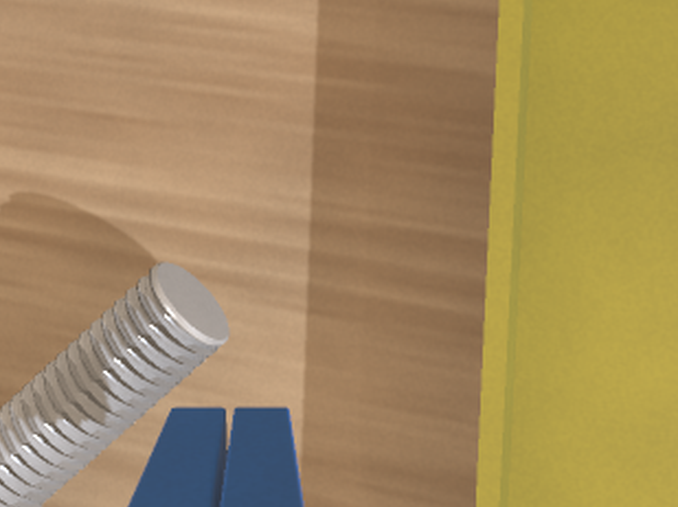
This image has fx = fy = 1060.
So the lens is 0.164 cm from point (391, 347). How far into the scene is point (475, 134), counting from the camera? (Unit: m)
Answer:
0.158 m
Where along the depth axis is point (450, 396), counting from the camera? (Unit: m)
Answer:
0.163 m
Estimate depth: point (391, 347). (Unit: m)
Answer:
It looks closer to 0.164 m, so I'd double-check that 0.164 cm.
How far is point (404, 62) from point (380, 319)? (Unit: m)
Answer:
0.04 m
